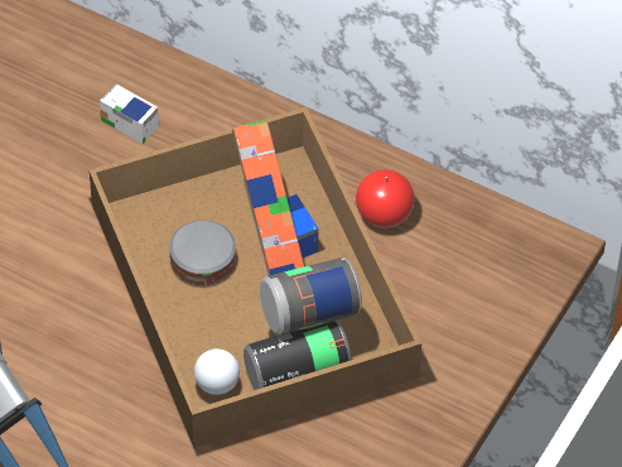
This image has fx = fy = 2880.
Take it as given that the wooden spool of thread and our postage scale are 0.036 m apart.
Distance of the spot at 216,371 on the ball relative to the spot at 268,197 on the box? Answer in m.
0.24
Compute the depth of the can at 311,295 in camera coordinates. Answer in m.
3.53
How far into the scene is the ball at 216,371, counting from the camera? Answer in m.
3.54
